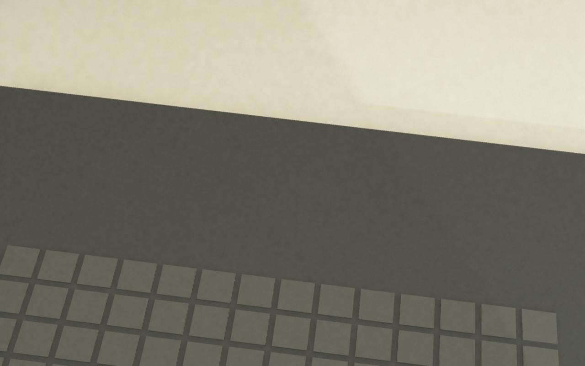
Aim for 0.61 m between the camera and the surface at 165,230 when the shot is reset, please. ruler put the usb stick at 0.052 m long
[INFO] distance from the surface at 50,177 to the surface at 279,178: 0.117 m.
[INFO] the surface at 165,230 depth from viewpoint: 0.446 m.
